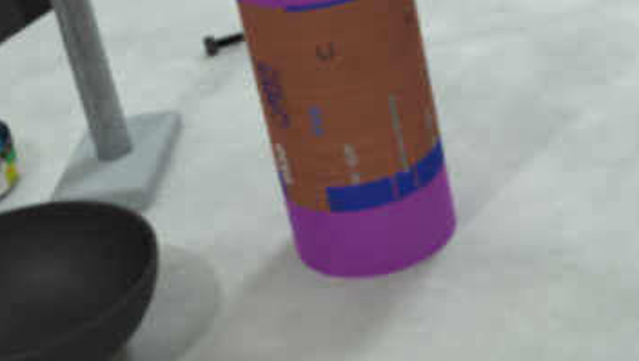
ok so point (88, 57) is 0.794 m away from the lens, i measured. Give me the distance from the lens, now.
The camera is 0.794 m from point (88, 57).
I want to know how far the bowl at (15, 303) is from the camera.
It's 0.725 m away.
